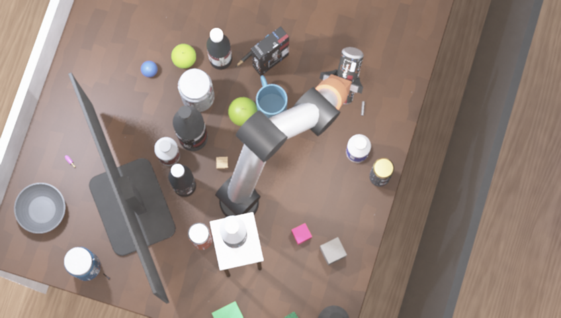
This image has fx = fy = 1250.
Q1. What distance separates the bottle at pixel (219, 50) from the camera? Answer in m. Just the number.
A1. 3.13

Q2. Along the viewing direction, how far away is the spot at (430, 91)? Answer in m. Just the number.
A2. 4.24

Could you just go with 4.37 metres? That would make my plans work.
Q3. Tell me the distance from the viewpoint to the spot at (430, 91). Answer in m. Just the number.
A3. 4.24

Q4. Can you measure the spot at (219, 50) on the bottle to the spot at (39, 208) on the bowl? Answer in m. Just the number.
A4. 0.62

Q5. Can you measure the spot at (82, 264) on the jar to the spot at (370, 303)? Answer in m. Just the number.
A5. 1.32

